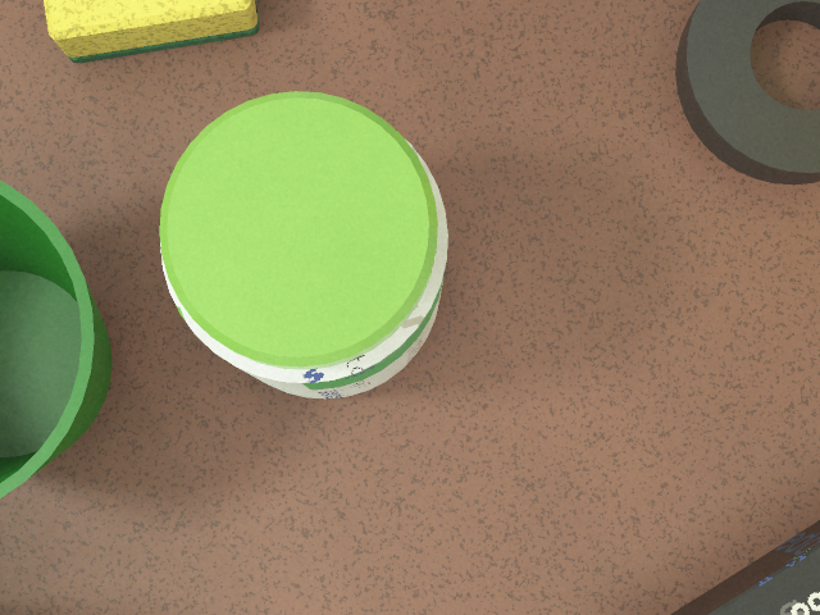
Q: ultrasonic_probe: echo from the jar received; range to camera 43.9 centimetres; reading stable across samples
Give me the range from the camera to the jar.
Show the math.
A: Depth = 43.9 cm (from the question)
Answer: 43.9 cm
